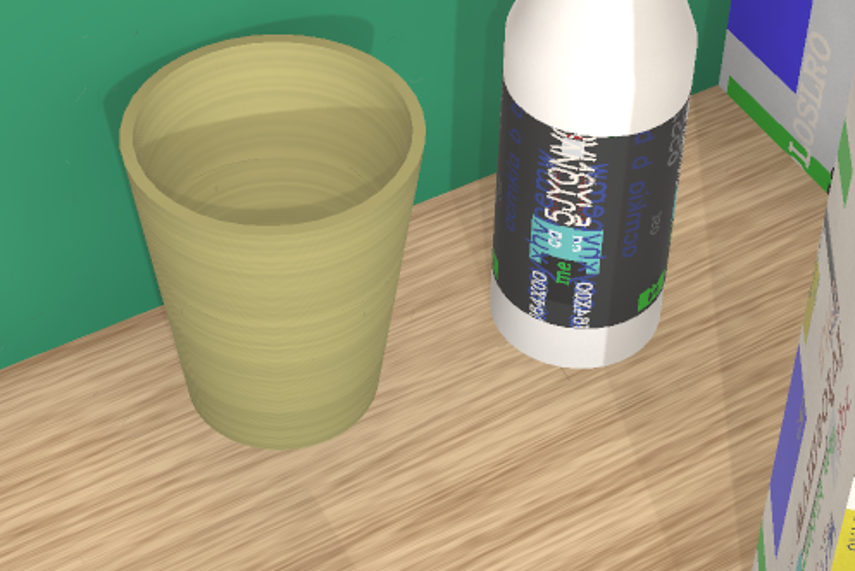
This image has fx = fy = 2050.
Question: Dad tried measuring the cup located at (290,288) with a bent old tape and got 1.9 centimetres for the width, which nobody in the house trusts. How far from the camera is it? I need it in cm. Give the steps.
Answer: Physical size ≈ 6.3 cm
Edge pixels: (155, 274), (412, 202)
Apparent size = √((412 - 155)² + (274 - 202)²) = 267 px
Depth = focal length × physical size / apparent size = 2050 × 6.3 / 267 = 48.4 cm
